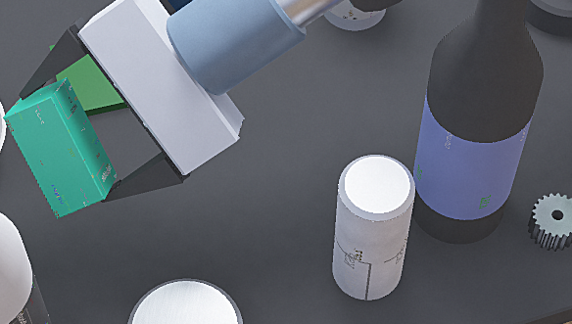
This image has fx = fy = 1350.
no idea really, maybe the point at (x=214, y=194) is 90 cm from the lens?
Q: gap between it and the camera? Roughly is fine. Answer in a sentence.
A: The depth is 108 cm.
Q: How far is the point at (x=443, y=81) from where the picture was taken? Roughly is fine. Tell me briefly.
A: 90 cm, roughly.
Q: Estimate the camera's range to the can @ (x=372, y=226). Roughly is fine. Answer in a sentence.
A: It's roughly 92 cm from the lens.
